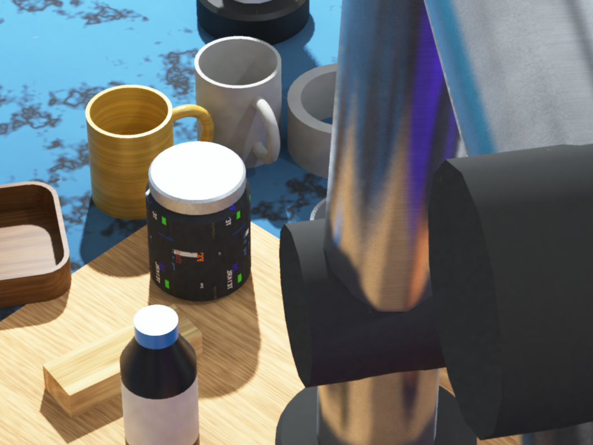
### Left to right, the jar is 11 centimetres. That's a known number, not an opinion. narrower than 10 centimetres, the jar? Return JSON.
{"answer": false}

